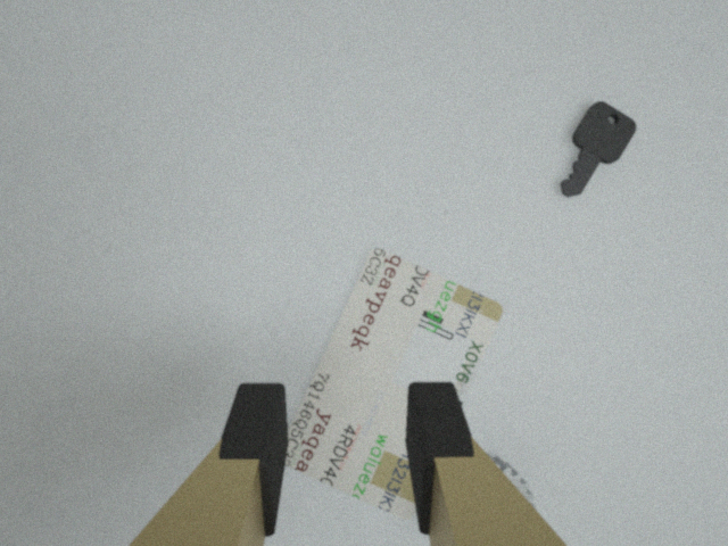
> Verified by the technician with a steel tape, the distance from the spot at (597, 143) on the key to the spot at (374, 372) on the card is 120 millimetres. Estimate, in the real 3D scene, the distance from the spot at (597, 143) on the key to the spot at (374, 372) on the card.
120 millimetres
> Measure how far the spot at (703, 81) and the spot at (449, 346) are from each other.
143 millimetres
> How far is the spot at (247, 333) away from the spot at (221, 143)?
72 millimetres
